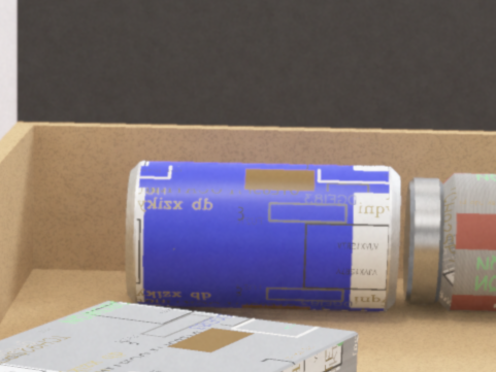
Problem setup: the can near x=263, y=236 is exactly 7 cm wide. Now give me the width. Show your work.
True size = 7.0 cm (as stated)
There's nothing to calculate: the width is 7.0 cm.
